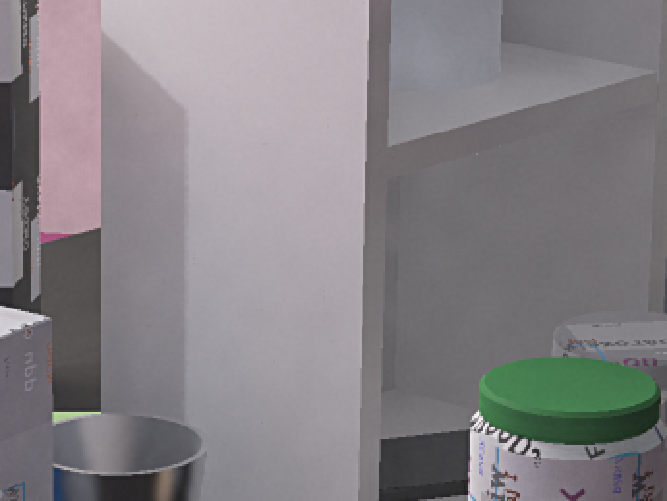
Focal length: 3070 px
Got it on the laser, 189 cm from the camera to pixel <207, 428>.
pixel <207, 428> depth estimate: 189 cm
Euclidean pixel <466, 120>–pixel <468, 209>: 27 cm
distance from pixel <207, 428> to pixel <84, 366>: 40 cm
